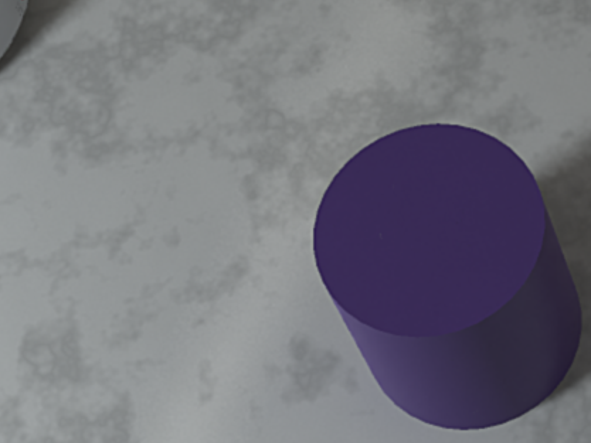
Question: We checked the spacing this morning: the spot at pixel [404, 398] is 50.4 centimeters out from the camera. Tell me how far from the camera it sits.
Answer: 50.4 centimeters.

